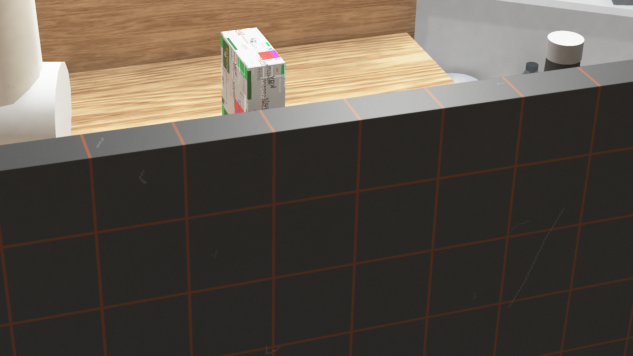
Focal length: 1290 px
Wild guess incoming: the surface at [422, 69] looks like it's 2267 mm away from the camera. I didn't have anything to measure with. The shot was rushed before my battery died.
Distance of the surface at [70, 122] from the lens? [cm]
126.3 centimeters

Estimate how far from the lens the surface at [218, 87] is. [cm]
165.5 centimeters

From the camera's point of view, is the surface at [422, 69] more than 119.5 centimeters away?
Yes

